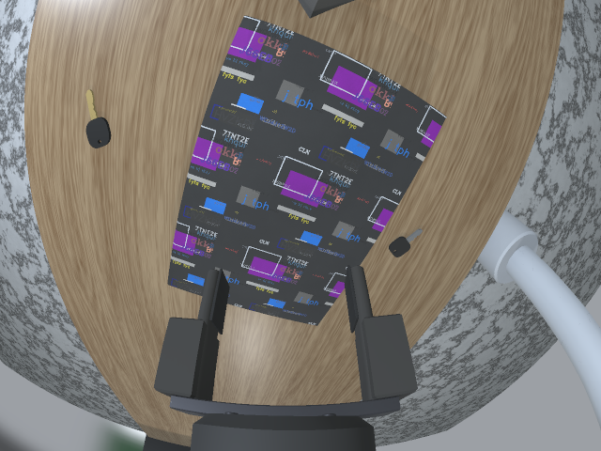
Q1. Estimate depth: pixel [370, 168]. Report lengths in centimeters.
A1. Around 18.6 centimetres

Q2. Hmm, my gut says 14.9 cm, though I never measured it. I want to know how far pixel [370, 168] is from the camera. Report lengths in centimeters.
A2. Around 18.6 centimetres

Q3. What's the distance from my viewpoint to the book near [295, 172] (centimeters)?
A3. Around 18.4 centimetres

